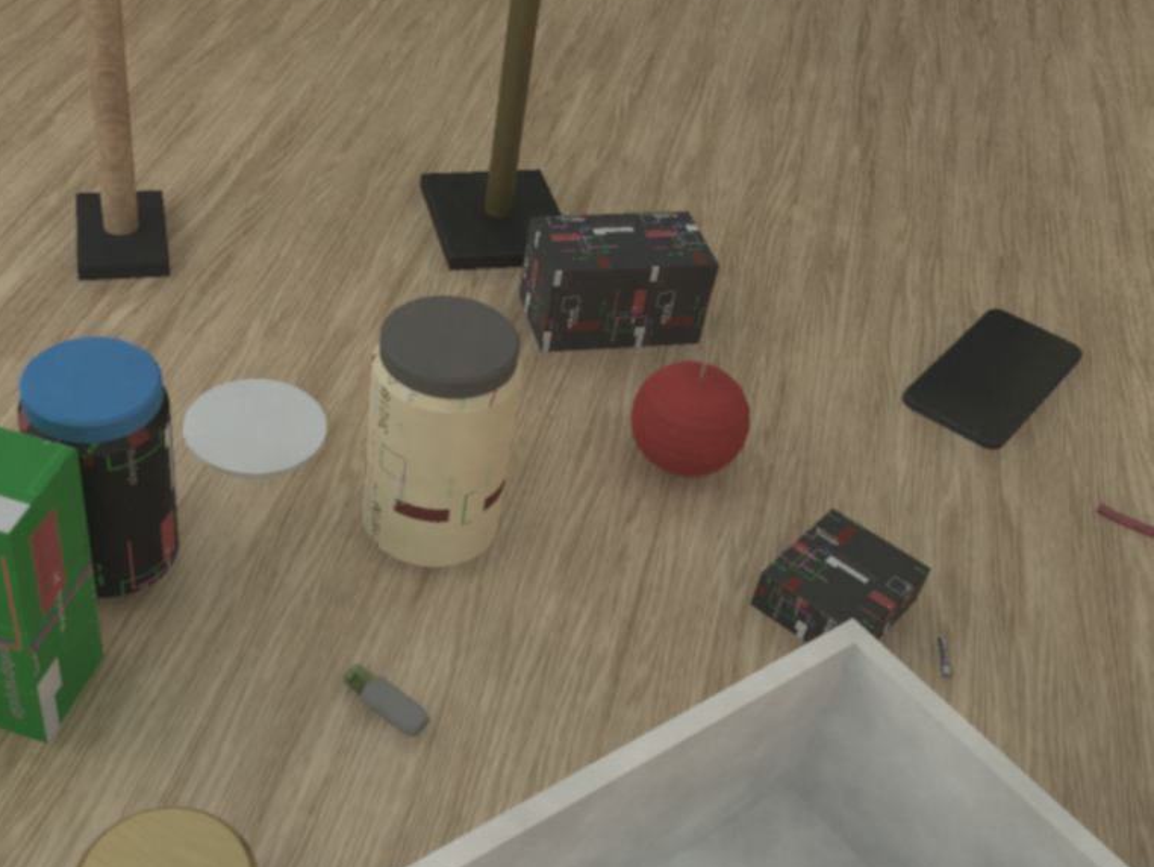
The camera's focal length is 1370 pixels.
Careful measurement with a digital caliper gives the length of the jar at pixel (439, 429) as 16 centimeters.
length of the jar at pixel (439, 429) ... 16 centimeters
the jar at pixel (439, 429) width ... 8 centimeters
